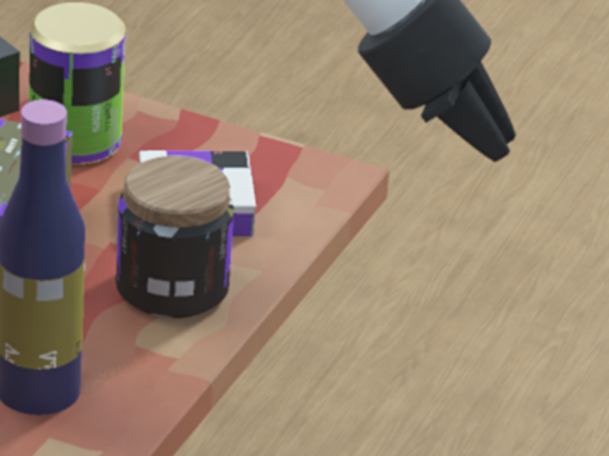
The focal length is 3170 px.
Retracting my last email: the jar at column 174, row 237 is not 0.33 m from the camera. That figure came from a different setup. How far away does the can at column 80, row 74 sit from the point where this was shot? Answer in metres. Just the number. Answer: 2.43
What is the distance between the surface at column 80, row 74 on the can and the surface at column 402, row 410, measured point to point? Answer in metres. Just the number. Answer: 0.95
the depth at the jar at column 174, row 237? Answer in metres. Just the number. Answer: 2.28
